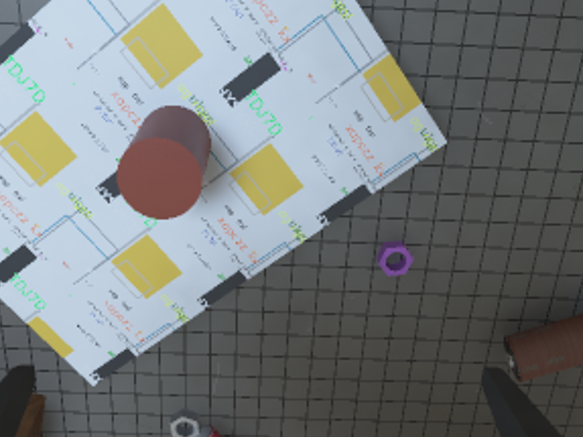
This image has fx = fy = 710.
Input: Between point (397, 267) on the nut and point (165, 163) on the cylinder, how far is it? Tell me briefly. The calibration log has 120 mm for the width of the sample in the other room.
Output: I'd say 120 mm.
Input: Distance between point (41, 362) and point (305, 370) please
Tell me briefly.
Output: The distance is about 121 mm.
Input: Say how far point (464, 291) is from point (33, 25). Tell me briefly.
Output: About 201 mm.
